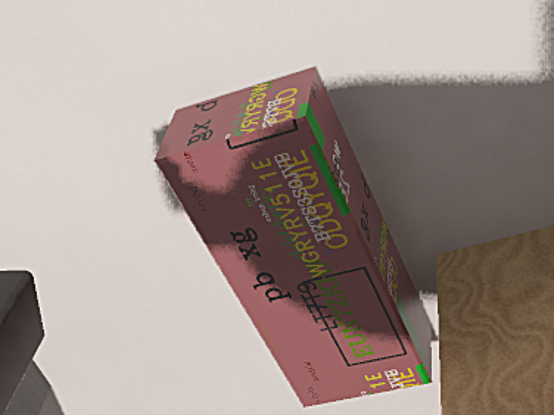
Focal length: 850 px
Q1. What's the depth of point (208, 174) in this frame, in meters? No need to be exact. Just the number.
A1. 0.18

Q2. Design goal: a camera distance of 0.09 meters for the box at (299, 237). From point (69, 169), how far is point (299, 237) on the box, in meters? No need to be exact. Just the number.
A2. 0.06

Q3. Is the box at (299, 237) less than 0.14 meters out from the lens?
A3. No

